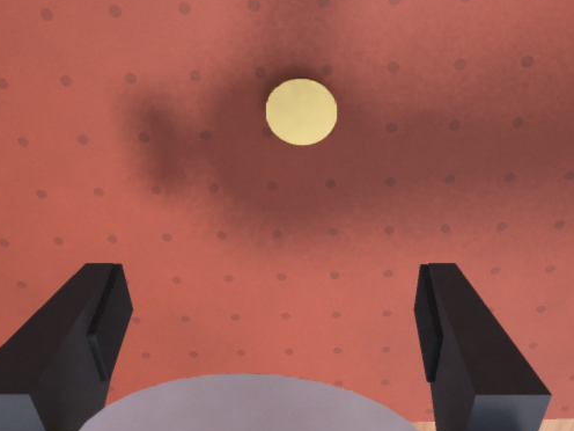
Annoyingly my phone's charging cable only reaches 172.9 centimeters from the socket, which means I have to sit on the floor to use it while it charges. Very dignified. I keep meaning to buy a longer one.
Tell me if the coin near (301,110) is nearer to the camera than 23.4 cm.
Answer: yes
